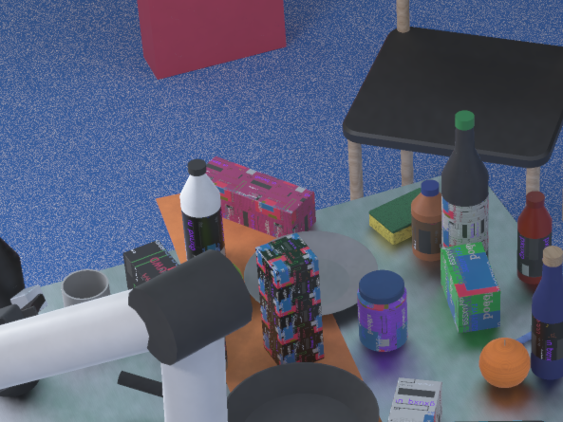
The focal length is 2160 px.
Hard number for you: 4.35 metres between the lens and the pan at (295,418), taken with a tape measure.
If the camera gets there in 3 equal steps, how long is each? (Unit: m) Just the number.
1.45
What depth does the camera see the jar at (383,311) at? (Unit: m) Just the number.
4.42
